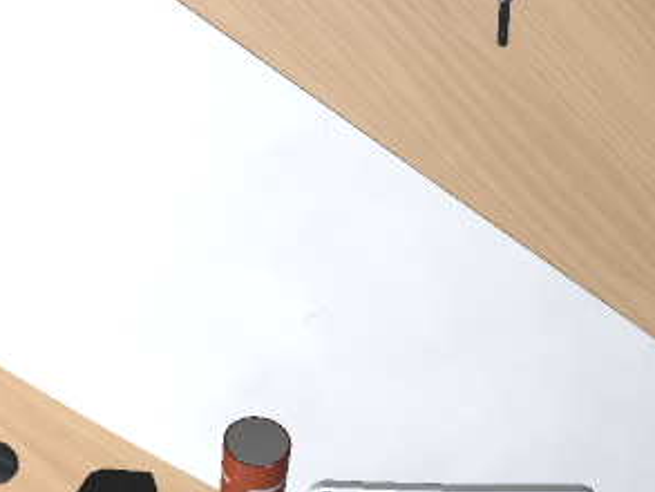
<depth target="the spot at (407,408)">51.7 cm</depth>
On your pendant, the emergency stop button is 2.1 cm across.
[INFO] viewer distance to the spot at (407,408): 51.7 cm
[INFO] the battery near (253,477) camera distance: 50.8 cm
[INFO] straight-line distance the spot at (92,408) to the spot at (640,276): 31.7 cm
